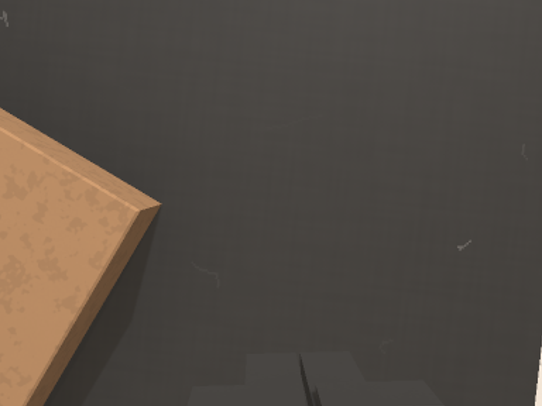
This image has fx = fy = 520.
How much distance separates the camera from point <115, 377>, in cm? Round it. 19 cm
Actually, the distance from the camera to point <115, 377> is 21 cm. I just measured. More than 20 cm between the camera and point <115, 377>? yes
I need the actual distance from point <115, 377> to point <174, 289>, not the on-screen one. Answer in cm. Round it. 4 cm
